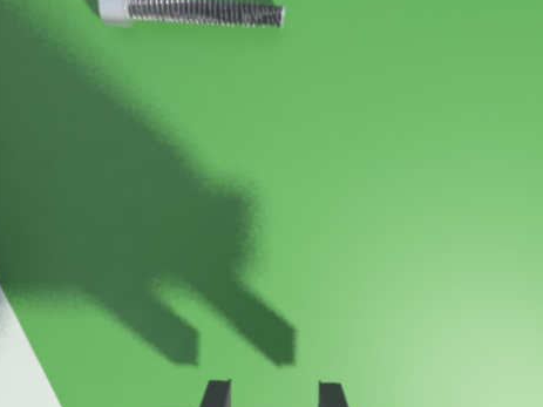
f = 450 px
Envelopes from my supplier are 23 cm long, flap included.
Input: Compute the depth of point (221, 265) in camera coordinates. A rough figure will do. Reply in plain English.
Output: That's 15 cm.
